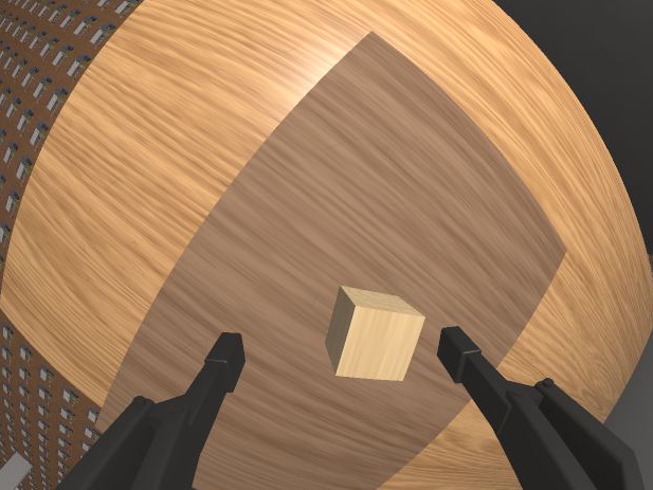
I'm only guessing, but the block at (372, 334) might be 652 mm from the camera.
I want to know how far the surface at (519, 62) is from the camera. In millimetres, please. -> 196 mm or so.
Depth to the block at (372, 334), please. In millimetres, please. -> Around 153 mm.
